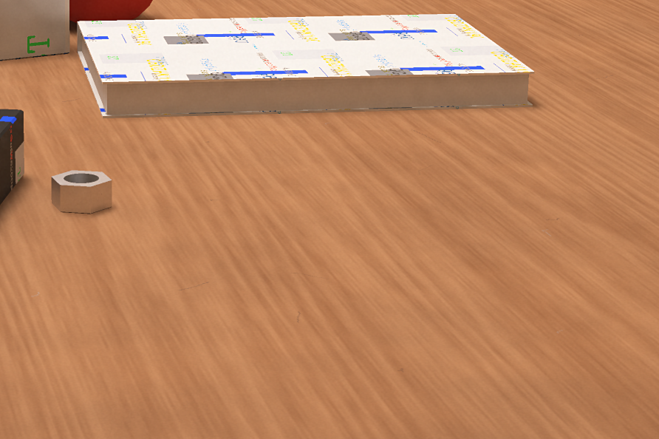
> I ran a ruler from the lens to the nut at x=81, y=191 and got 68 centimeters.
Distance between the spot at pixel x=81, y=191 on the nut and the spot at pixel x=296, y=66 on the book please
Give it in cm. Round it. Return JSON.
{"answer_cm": 19}
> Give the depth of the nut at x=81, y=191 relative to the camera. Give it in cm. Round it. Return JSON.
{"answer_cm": 68}
